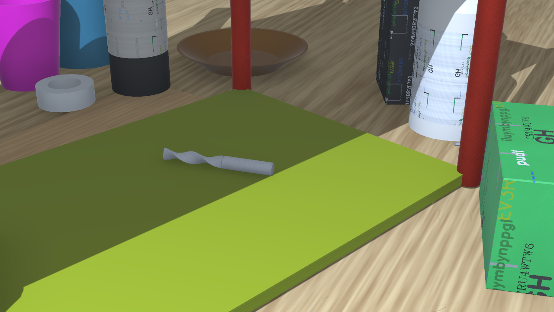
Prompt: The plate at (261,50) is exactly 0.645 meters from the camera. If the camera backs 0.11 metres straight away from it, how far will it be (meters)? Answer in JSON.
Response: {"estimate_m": 0.755}

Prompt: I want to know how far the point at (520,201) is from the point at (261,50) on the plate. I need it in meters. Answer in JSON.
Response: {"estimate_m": 0.374}

